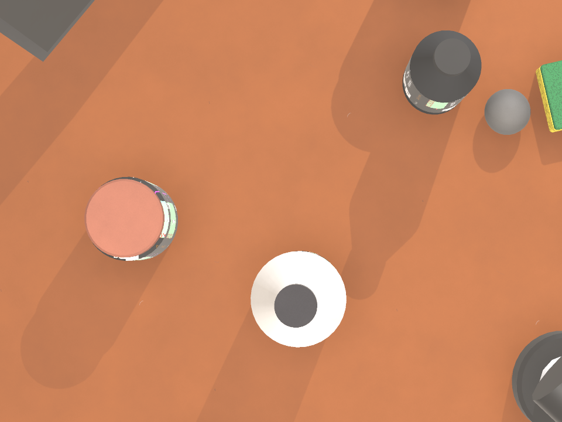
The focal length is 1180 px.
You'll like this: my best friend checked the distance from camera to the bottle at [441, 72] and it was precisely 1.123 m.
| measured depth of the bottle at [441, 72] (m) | 1.123 |
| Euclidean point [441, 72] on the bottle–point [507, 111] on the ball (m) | 0.149 |
